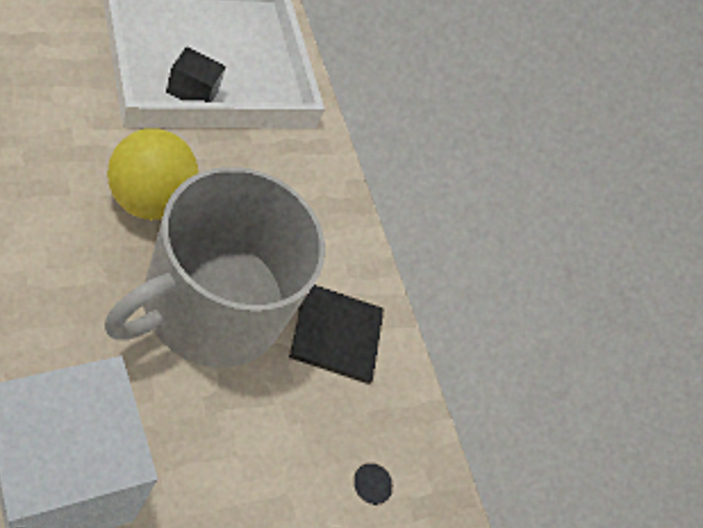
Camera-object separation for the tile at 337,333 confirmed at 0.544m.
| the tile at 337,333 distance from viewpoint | 0.544m |
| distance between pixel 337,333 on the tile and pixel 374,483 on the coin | 0.105m |
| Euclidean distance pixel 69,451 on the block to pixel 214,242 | 0.227m |
